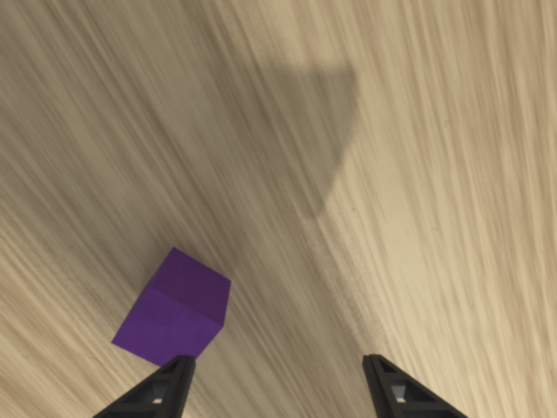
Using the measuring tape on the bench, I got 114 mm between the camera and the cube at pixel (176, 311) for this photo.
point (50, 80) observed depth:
113 mm
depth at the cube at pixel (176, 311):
114 mm
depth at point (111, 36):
109 mm
